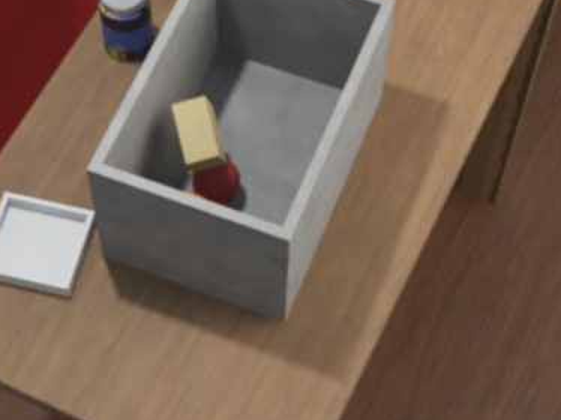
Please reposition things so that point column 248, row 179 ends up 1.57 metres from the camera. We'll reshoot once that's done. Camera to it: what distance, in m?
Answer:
1.95 metres.
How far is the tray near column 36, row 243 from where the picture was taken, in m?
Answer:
1.89 metres.
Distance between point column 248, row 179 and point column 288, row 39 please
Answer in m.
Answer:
0.2 metres.
